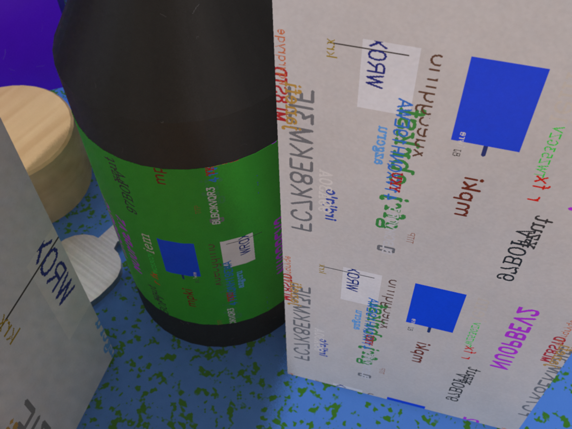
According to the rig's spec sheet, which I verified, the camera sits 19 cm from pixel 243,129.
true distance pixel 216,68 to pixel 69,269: 9 cm
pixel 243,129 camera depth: 19 cm
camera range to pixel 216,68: 18 cm
